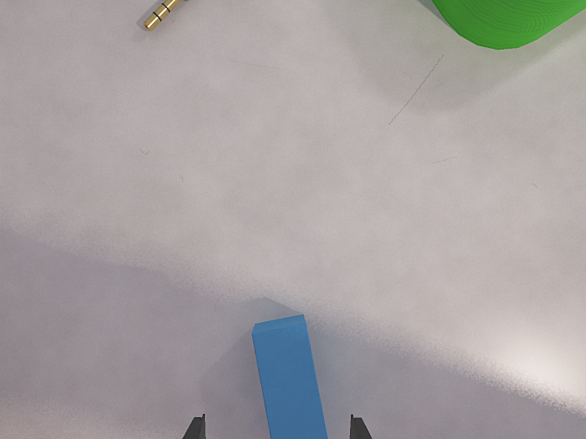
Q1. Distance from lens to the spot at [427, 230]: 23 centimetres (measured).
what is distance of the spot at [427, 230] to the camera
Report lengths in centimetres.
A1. 23 cm

